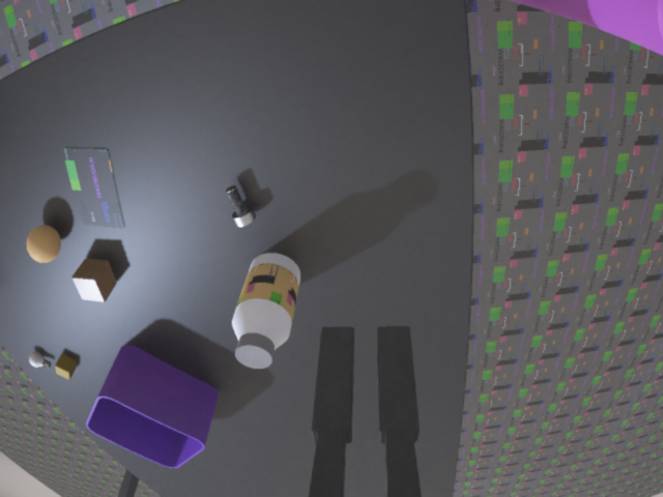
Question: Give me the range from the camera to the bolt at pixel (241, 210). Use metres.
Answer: approximately 0.346 m

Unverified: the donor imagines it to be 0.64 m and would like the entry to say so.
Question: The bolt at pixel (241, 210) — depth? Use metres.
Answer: approximately 0.346 m

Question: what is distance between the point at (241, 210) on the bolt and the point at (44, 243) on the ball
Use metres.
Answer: approximately 0.223 m

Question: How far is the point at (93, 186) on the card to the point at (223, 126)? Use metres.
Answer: approximately 0.151 m

